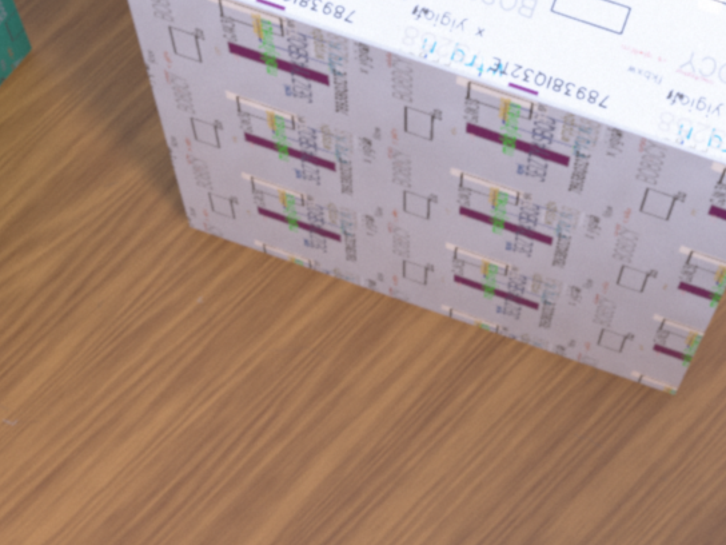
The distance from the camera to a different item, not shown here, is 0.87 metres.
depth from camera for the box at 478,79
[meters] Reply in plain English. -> Close to 0.52 metres.
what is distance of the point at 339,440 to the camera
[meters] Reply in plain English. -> 0.7 metres or so.
